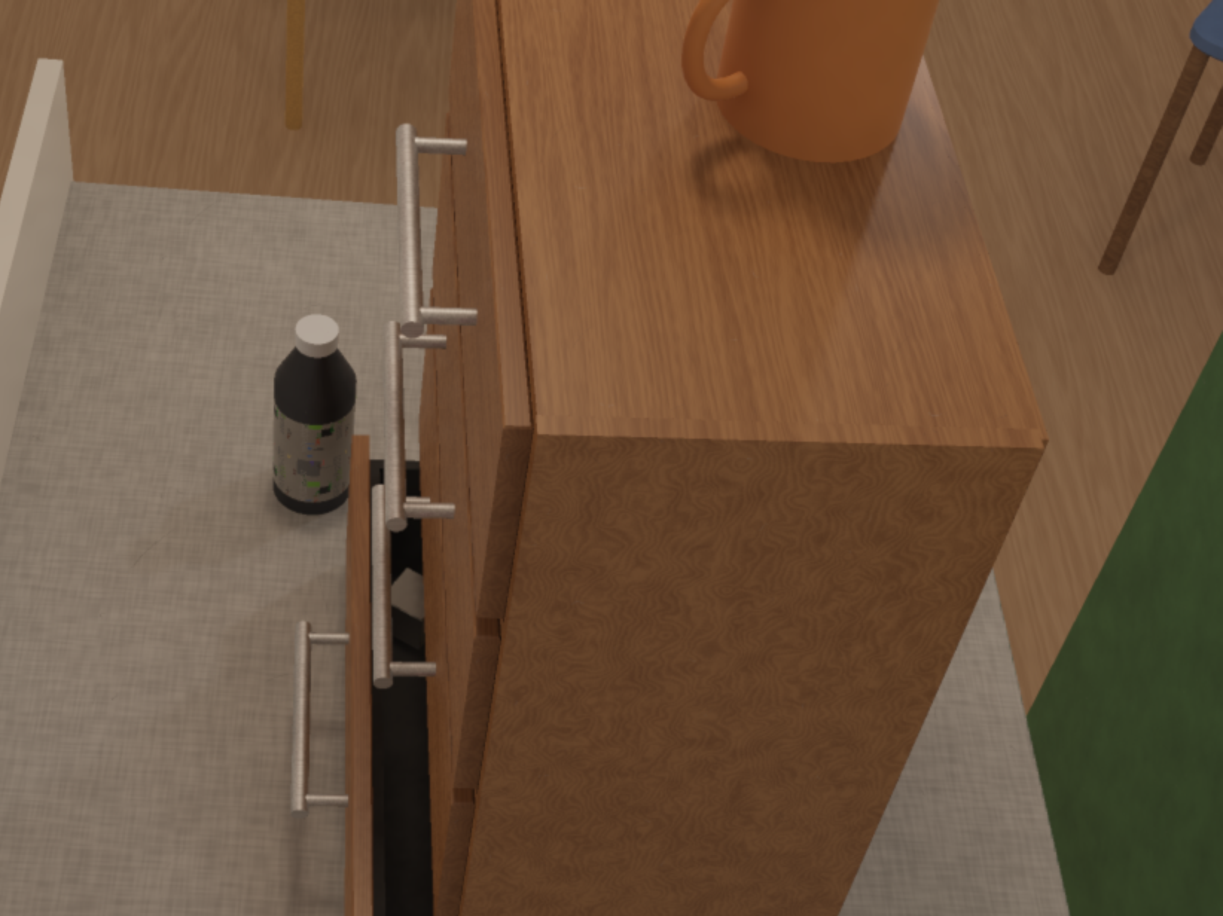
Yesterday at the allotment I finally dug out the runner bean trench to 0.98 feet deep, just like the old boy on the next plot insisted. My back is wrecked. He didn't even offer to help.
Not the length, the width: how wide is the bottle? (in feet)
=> 0.2 feet
